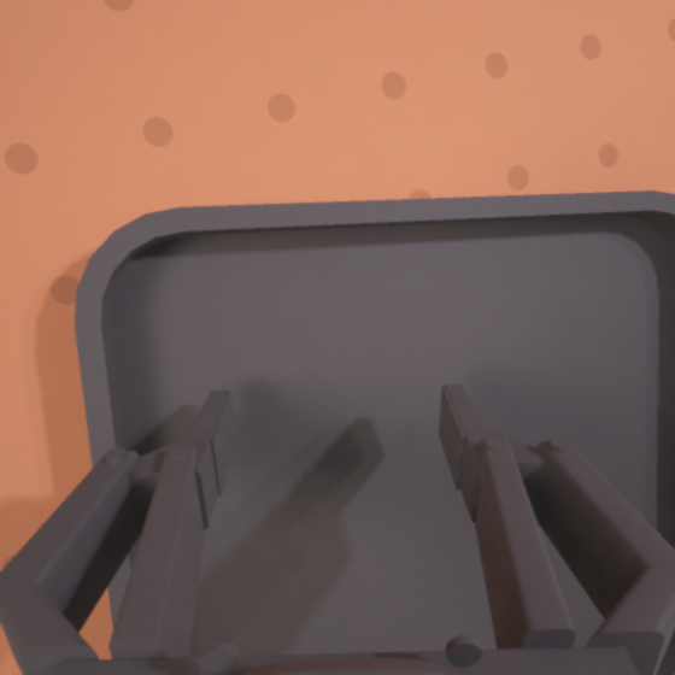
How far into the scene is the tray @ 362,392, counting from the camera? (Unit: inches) 7.1
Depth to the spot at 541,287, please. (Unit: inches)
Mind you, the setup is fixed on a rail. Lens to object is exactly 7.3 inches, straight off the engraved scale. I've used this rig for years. 7.3
